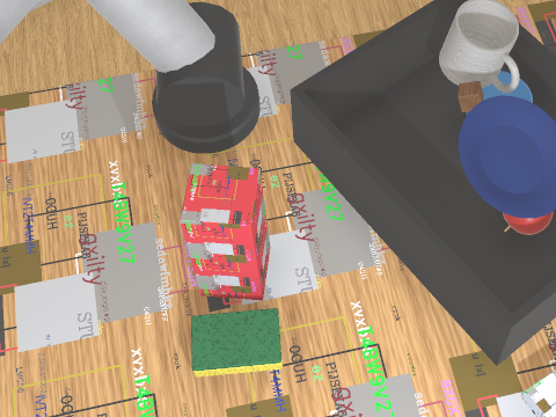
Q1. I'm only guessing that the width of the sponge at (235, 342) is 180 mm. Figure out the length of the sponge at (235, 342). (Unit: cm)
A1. around 10.1 cm

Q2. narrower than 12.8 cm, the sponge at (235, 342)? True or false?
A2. true

